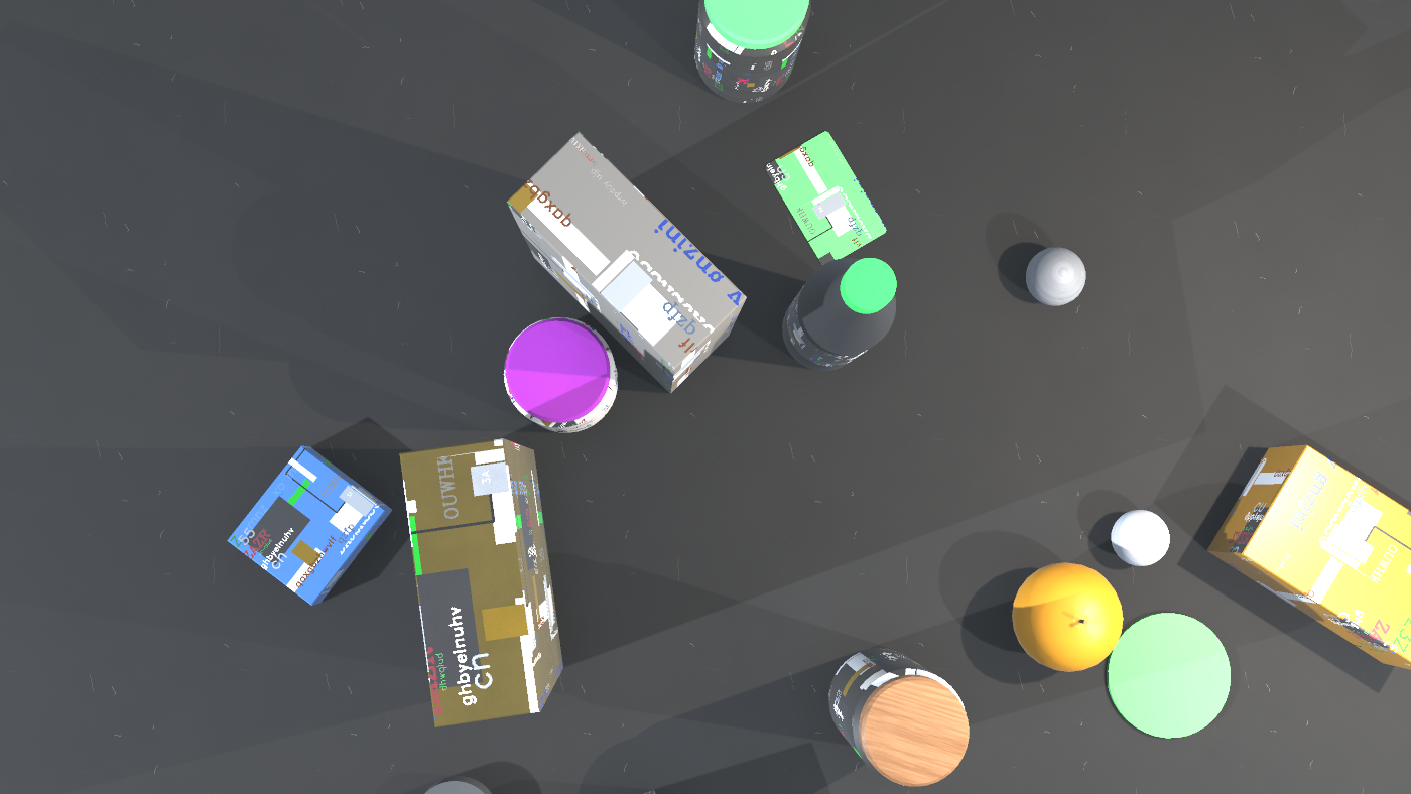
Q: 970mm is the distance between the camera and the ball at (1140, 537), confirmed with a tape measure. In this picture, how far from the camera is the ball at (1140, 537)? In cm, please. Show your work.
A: Depth = 97.0 cm, as given
Answer: 97.0 cm
